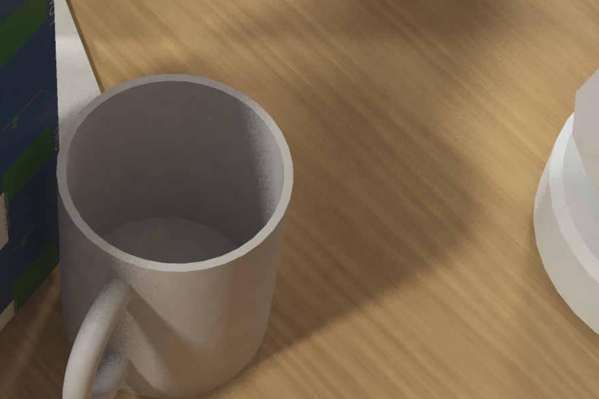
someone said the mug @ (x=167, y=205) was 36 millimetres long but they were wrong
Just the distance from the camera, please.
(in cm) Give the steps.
True size ≈ 12.0 cm
Edge pixels: (172, 73), (180, 396)
Size in pixels = √((180 − 172)² + (396 − 73)²) = 323 px
Focal length ≈ 1680 px
Distance = focal length × true size ÷ size in pixels = 1680 × 12.0 ÷ 323 = 62.4 cm
